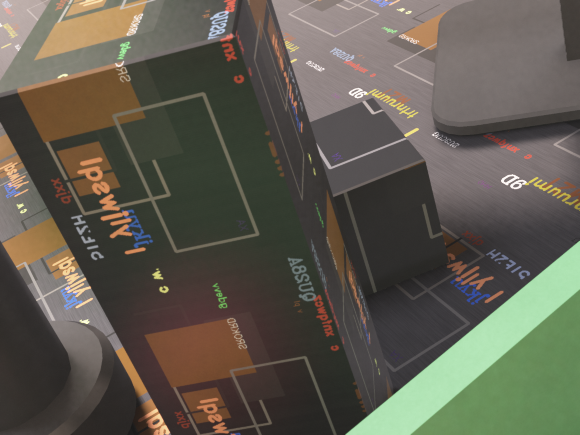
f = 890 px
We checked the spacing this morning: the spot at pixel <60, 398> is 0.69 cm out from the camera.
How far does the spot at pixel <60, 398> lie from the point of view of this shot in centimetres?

That 0.69 cm doesn't fit this picture. I'd estimate 38.8 cm.

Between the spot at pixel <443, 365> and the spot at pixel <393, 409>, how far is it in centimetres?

~1.8 cm

